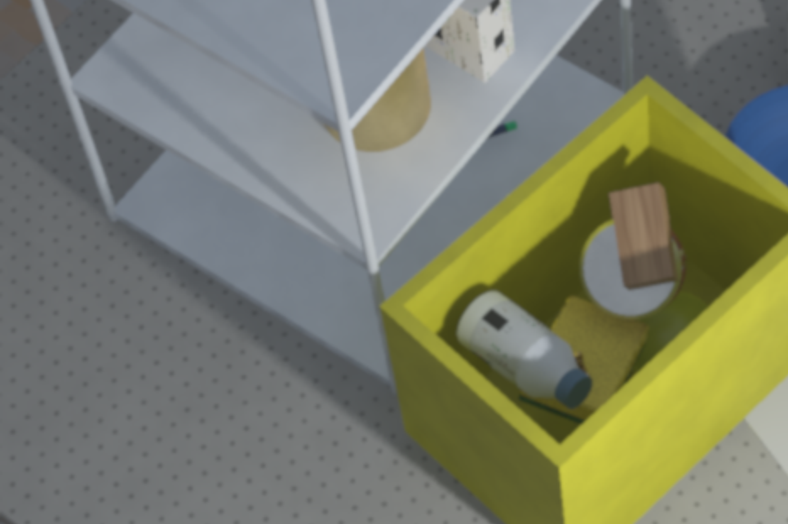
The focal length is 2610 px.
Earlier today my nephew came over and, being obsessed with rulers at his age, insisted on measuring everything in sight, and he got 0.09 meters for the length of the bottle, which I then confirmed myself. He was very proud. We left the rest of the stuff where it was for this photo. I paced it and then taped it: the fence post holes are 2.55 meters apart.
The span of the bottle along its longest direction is 0.09 meters.
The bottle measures 0.04 meters across.
